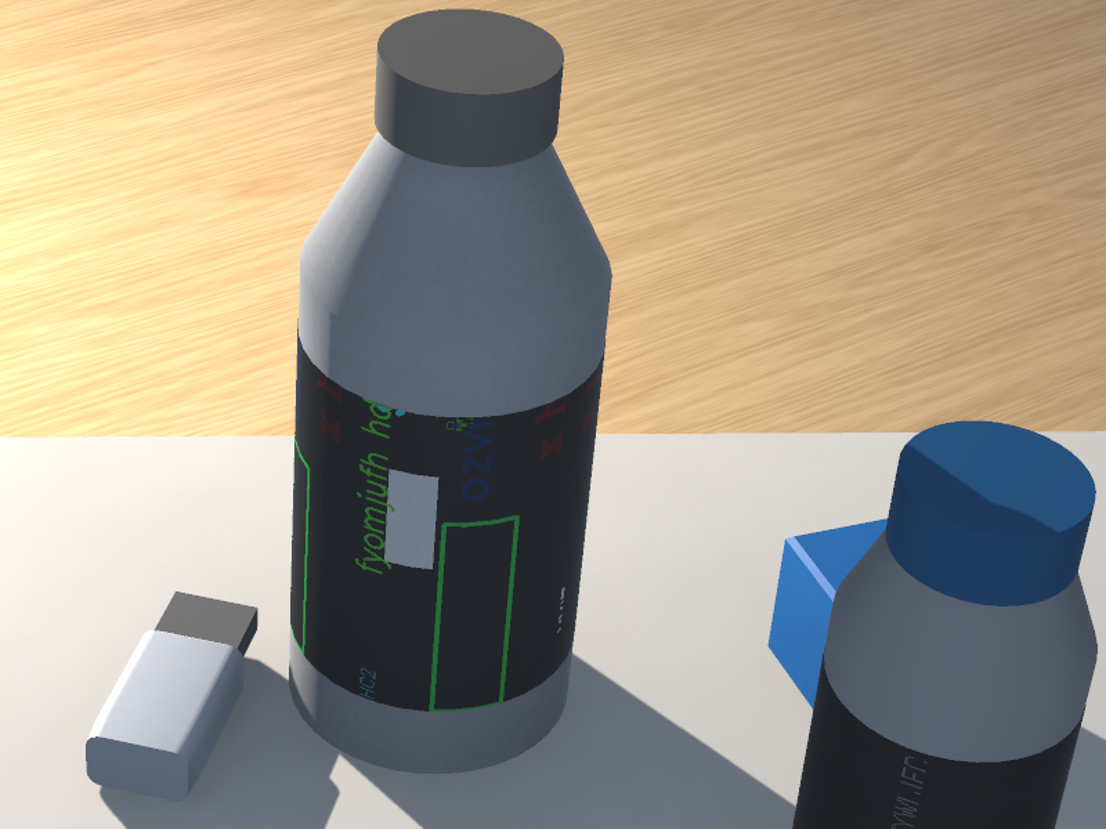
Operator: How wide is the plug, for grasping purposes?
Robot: ~2.1 cm
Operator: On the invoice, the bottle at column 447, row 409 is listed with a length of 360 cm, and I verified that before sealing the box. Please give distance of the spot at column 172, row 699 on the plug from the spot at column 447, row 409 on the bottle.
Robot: ~8.2 cm
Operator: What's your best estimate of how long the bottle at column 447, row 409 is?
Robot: I think there's been a mix-up: it looks like 13.8 cm, not 360 cm.
